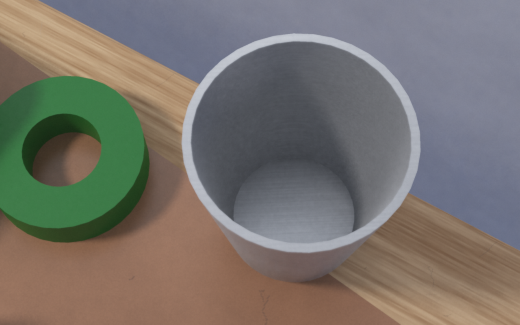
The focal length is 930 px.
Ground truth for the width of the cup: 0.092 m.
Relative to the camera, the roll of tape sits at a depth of 0.427 m.
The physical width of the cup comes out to 0.092 m.
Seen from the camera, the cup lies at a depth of 0.448 m.
